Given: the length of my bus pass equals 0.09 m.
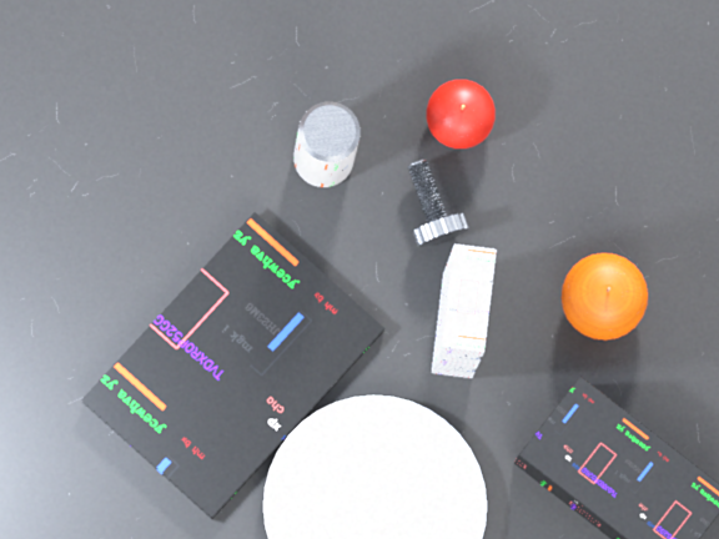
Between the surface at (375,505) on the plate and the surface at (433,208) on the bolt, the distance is 0.27 m.
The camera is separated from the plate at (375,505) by 4.98 m.
